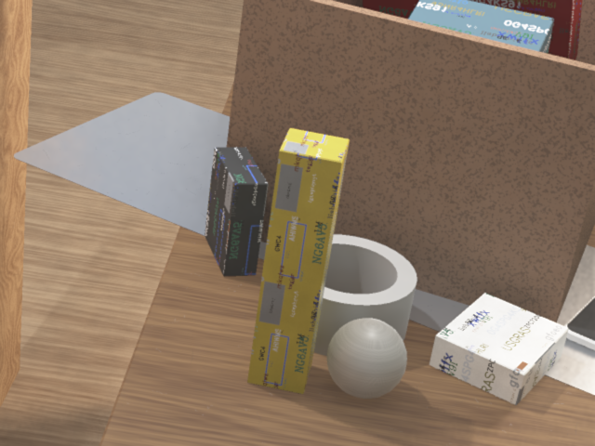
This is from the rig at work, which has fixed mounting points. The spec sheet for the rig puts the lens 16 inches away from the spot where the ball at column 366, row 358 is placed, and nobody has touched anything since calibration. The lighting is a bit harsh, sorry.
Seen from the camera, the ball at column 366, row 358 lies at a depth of 16 inches.
